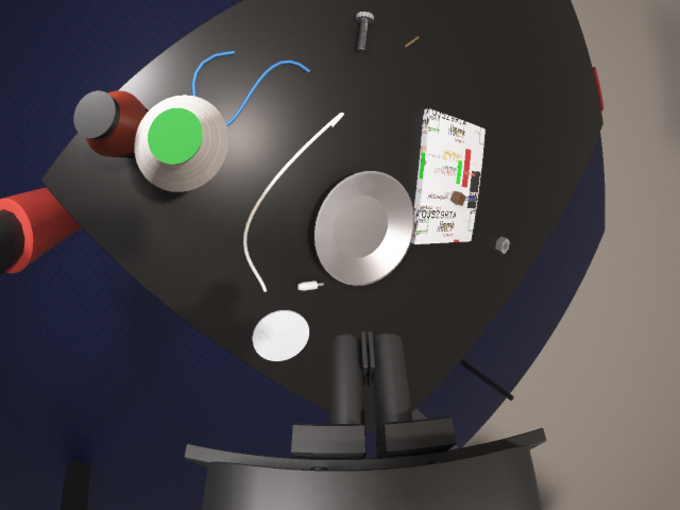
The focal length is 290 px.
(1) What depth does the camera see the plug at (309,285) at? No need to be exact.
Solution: 40 cm
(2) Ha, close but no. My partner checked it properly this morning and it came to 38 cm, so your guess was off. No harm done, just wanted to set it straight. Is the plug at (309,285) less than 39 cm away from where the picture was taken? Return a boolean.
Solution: true
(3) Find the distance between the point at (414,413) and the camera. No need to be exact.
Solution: 220 cm
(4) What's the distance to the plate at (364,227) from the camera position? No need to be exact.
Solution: 40 cm
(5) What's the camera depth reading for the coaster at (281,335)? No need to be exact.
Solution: 39 cm
